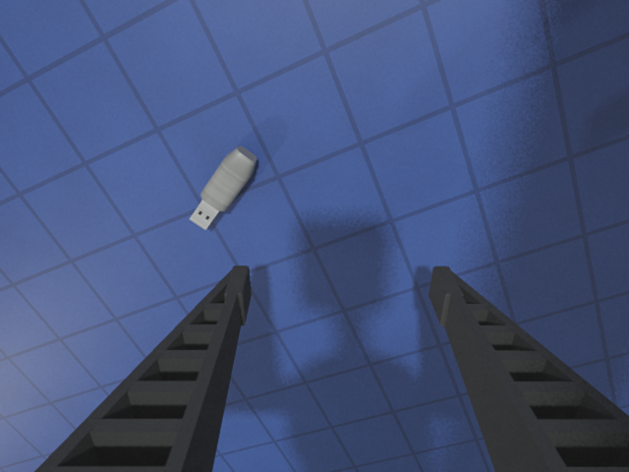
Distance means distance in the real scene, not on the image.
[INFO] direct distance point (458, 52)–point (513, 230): 7.7 cm
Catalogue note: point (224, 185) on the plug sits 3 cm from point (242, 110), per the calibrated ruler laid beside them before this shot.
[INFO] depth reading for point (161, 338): 22.3 cm
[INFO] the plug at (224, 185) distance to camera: 17 cm
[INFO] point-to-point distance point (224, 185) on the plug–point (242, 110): 3 cm
